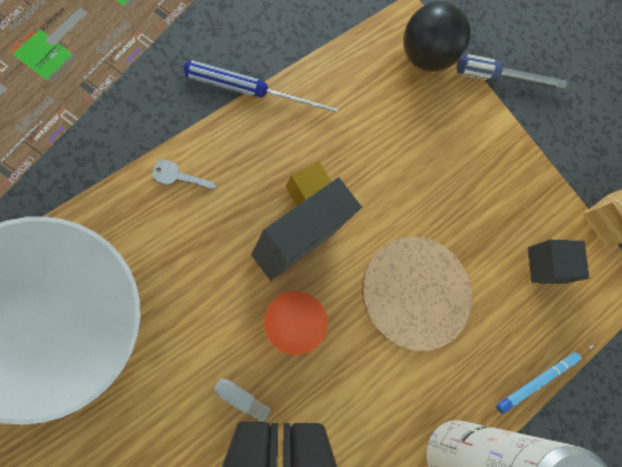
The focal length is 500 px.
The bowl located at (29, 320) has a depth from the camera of 346 millimetres.
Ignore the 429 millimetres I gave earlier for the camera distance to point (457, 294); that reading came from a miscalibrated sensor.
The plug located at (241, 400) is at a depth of 355 millimetres.
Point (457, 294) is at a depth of 425 millimetres.
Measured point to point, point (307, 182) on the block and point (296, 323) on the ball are 114 millimetres apart.
